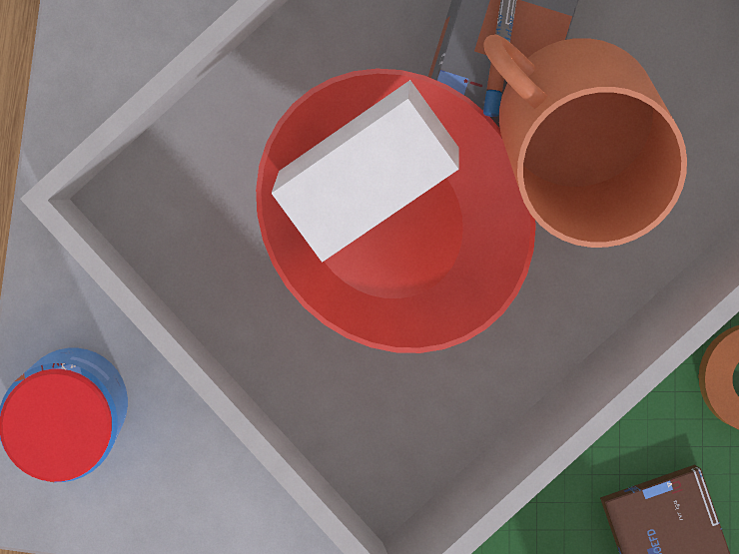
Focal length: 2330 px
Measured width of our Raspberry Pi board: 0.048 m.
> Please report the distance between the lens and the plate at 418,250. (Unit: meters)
1.31 m
